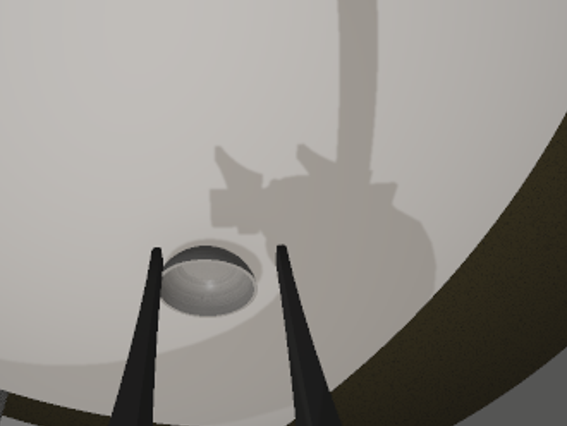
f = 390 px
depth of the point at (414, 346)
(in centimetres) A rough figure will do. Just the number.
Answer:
241
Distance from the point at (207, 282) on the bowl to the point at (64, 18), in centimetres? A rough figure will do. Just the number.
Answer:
25
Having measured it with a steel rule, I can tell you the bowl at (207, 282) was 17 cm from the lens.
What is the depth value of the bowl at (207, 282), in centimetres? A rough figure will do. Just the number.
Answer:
17
